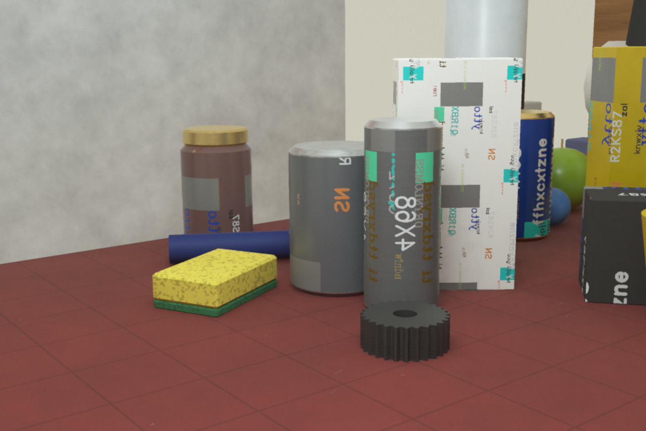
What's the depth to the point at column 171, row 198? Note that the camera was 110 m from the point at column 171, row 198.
Roughly 113.6 centimeters. The 110 m figure must have the wrong number or unit.
